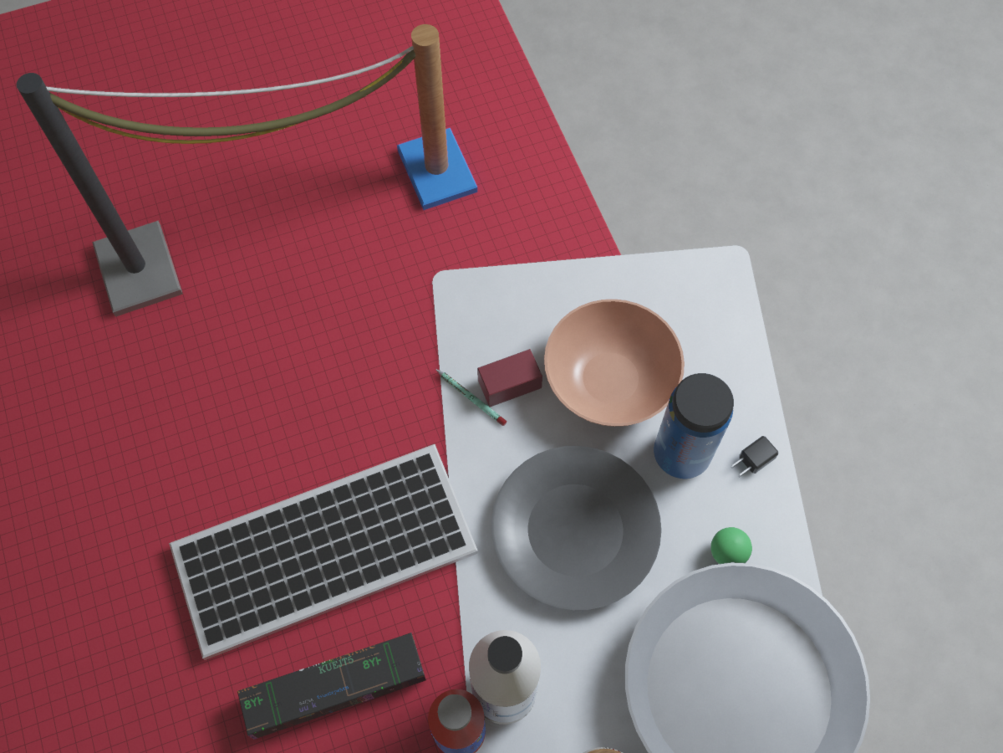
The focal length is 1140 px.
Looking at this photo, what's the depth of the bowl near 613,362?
It's about 1310 mm away.
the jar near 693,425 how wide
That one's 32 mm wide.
32 mm wide.
